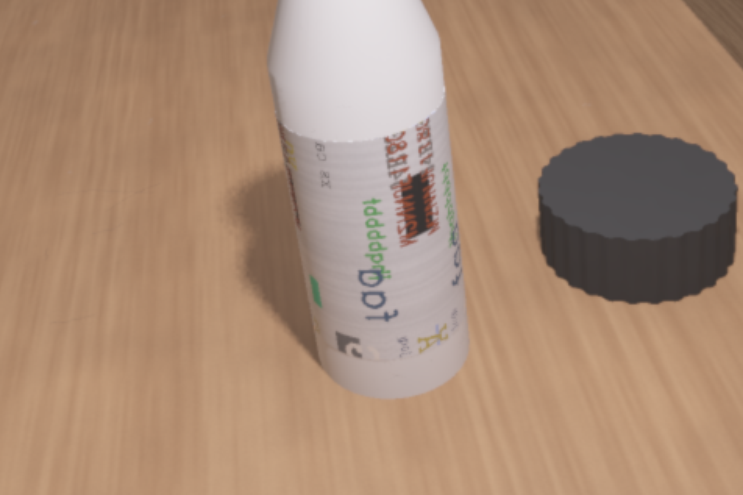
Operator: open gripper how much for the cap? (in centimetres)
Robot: 5.7
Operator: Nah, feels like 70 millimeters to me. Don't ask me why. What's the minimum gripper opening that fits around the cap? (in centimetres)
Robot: 5.7
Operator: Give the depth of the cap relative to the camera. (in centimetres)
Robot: 35.9
